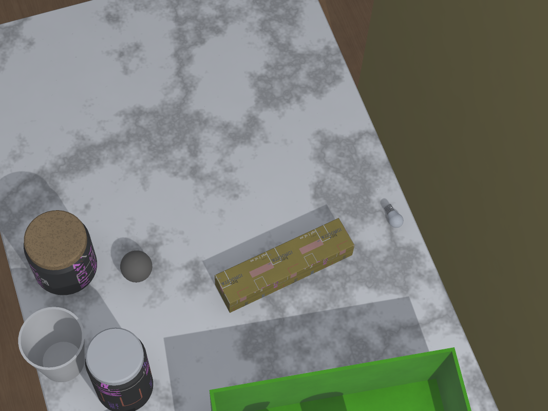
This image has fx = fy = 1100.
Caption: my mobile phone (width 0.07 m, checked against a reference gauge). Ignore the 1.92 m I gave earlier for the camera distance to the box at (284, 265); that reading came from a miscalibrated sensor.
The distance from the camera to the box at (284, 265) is 1.45 m.
